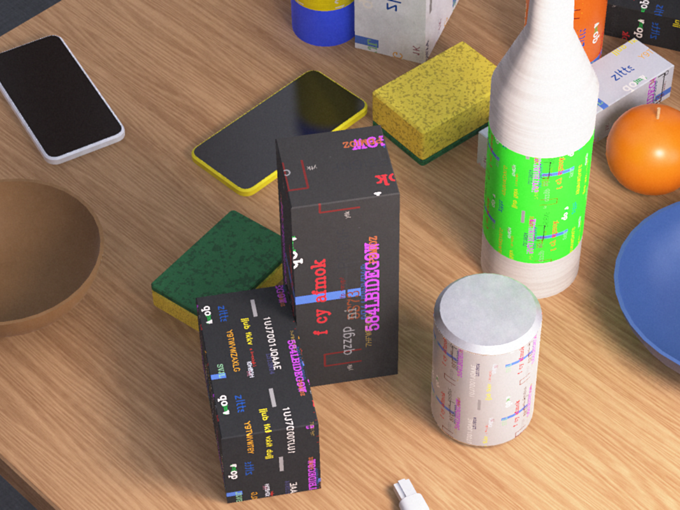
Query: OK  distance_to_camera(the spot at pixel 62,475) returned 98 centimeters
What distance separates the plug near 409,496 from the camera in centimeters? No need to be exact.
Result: approximately 96 centimeters
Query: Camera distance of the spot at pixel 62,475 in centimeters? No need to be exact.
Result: 98 centimeters
